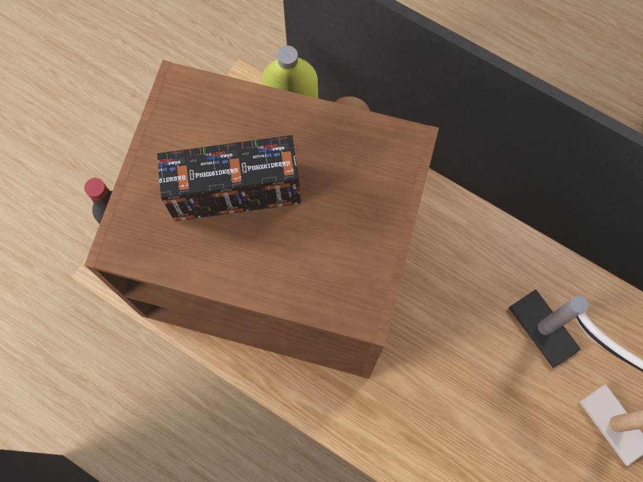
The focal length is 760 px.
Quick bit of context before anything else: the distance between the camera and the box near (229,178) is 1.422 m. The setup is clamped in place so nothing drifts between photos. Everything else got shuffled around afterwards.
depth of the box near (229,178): 1.422 m
